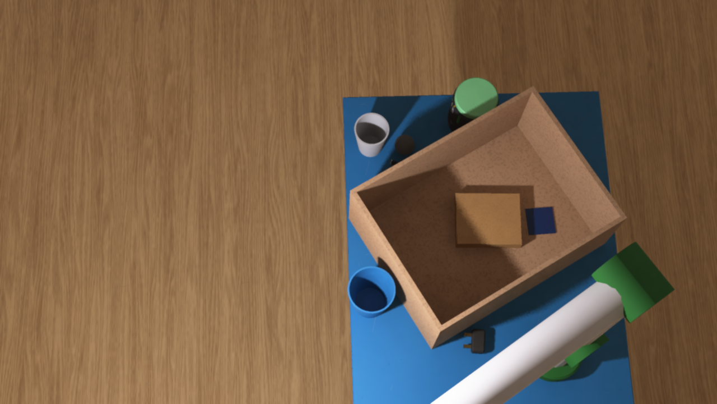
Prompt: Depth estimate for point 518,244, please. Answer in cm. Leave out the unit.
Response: 208

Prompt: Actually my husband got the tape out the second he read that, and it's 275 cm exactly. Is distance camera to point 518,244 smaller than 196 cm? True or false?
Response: false

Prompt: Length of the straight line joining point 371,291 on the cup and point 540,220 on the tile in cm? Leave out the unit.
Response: 48

